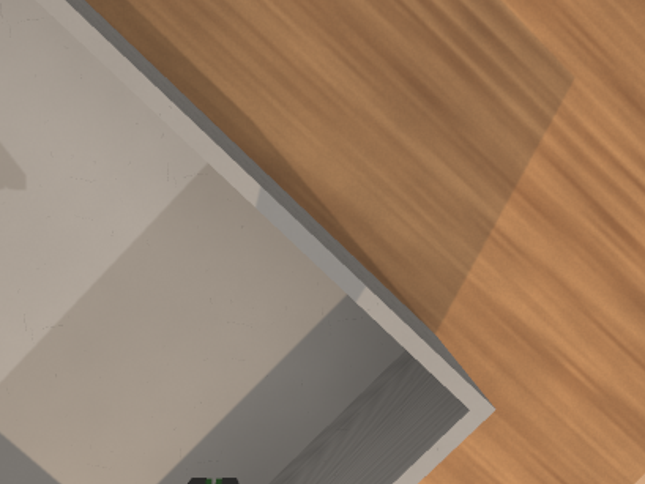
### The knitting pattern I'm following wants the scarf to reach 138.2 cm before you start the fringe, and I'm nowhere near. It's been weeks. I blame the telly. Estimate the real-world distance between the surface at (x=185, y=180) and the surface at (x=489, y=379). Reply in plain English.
About 11.8 cm.

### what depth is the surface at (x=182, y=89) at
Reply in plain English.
Depth: 20.7 cm.

